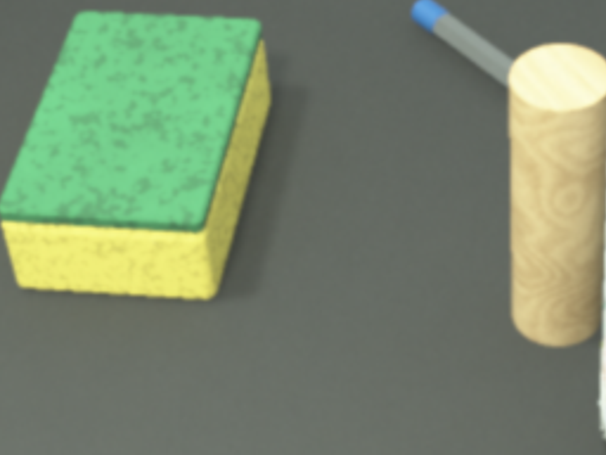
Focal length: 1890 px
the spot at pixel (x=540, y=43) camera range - 64 cm
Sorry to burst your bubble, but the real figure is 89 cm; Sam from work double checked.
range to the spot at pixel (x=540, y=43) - 89 cm
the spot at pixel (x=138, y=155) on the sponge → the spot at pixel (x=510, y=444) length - 20 cm
